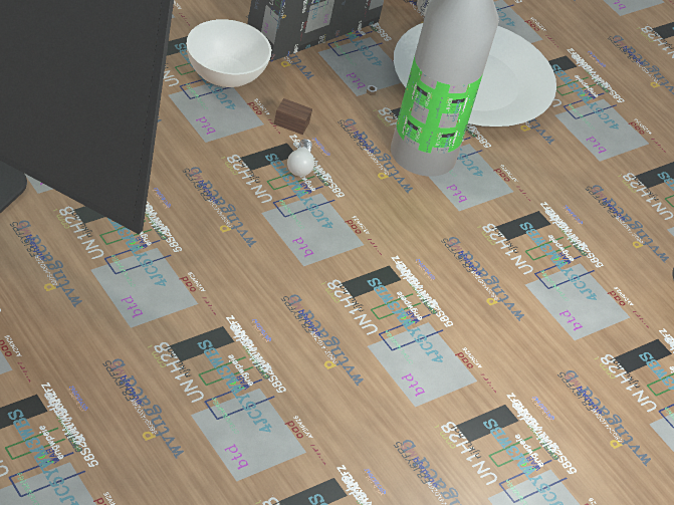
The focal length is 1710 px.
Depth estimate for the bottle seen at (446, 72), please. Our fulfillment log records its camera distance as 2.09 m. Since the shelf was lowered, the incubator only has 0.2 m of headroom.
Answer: The depth is 2.09 m.
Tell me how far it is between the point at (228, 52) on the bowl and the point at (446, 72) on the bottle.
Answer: Straight line: 0.35 m.
